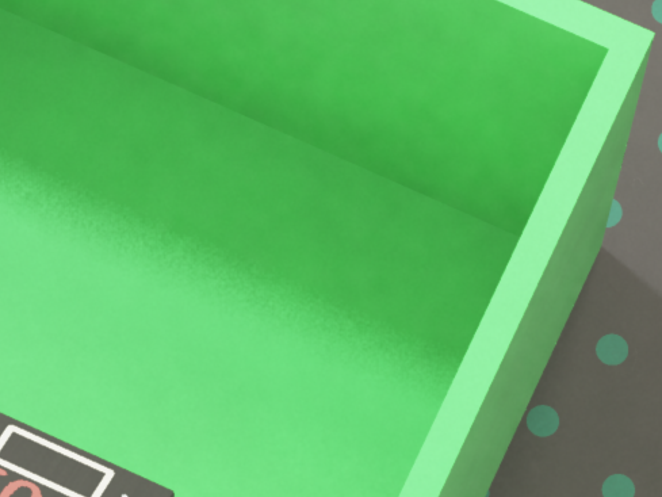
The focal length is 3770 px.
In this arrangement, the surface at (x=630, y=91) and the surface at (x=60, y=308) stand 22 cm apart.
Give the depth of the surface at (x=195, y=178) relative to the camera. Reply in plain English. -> 108.3 cm.
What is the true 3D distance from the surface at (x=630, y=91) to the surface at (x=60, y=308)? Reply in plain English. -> 22 cm
